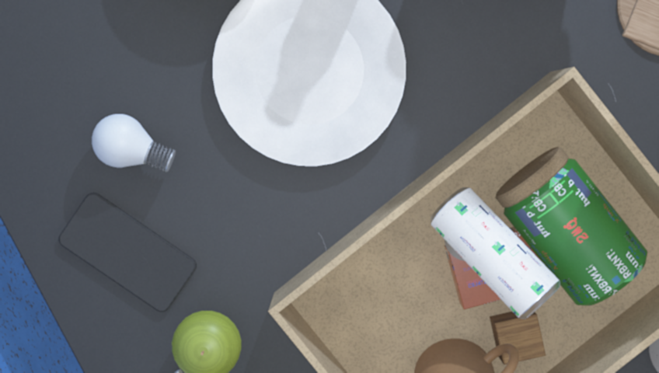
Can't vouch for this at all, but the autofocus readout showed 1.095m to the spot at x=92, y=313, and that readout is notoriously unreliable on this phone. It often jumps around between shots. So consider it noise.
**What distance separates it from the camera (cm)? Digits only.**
123.8

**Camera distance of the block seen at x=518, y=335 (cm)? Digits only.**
119

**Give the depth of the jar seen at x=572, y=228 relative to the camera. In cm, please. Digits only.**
110.6

